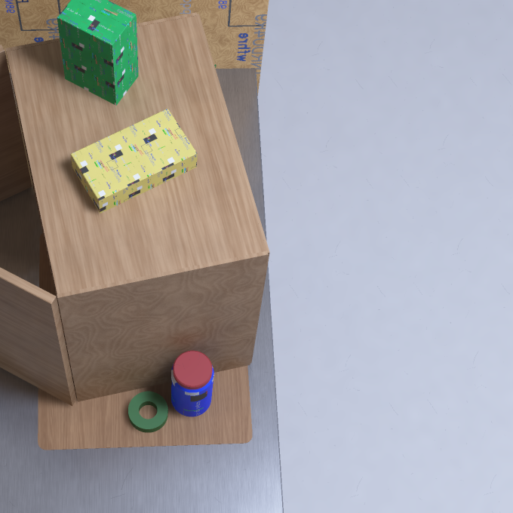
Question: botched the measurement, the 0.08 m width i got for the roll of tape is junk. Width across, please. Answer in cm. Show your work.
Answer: Depth ≈ 210.8 cm
Opposite edges: (128, 412), (167, 412)
Size in the image = 167 - 128 = 39 px
Focal length ≈ 1230 px
True size = depth * size in the image / focal length = 210.8 * 39 / 1230 = 6.7 cm
